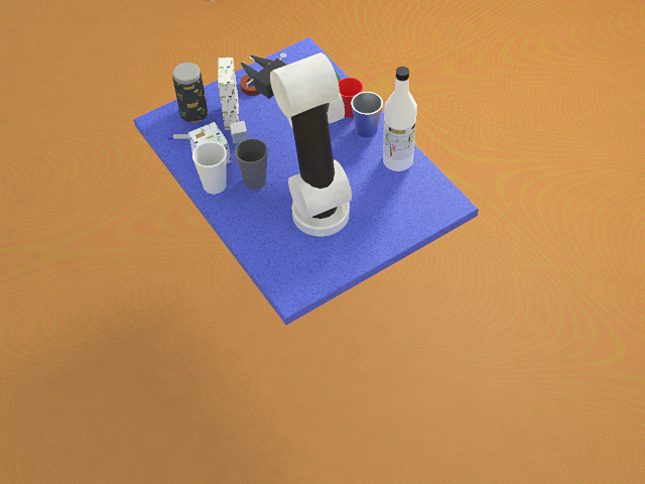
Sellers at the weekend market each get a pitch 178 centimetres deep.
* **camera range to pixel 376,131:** 252 centimetres
